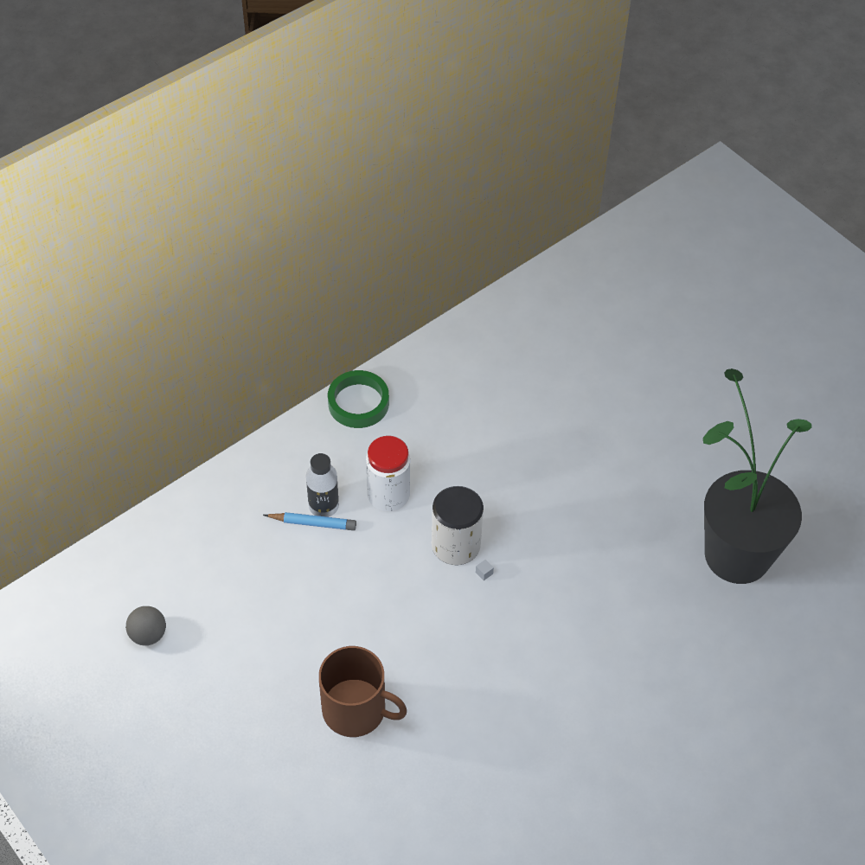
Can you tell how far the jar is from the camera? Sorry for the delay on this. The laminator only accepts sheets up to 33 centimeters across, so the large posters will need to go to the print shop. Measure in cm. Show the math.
True span ≈ 6.3 cm
Endpoints: (367, 473), (409, 473)
Span in pixels = 409 - 367 = 42 px
Focal length ≈ 1540 px
Distance = focal length × true span / span in pixels = 1540 × 6.3 / 42 = 231.0 cm
